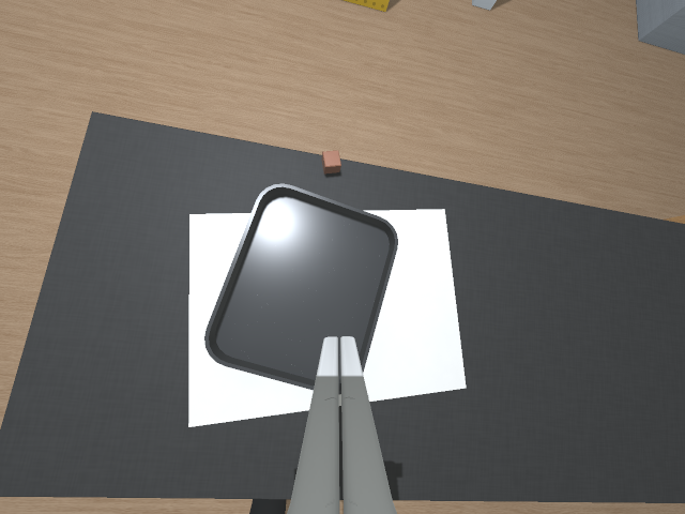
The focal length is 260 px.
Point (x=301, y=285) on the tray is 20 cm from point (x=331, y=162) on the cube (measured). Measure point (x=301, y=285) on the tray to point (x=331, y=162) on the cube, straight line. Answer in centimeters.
20 cm.
